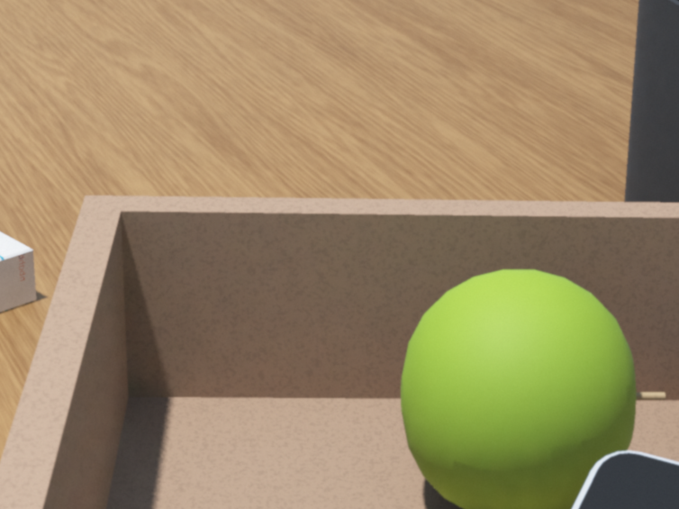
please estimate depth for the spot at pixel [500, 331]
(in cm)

48.6 cm.

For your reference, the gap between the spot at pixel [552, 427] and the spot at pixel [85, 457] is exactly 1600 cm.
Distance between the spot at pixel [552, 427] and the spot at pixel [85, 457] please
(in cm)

It looks closer to 13.5 cm, so I'd double-check that 1600 cm.

